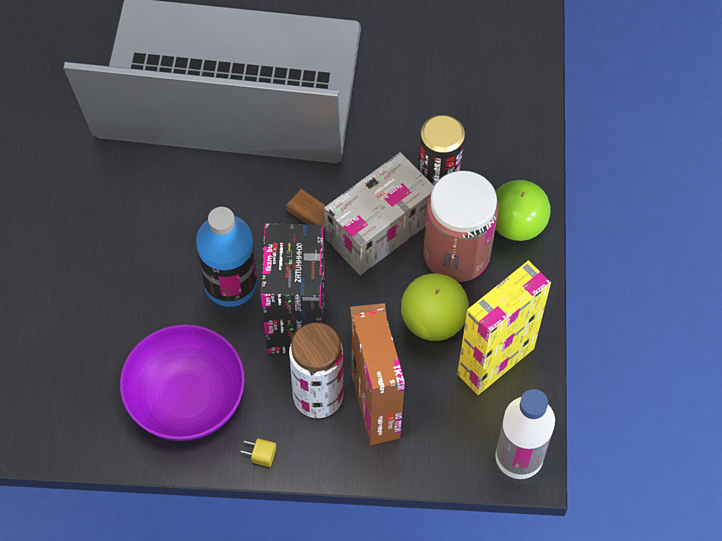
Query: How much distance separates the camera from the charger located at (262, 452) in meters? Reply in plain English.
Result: Its depth is about 1.84 meters.
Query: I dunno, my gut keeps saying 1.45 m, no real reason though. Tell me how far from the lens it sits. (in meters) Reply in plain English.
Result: I'd estimate 1.84 meters.
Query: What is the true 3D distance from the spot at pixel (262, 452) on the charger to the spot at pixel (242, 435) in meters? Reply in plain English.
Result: Straight line: 0.05 meters.
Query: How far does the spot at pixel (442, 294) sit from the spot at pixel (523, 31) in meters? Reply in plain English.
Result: ~0.46 meters
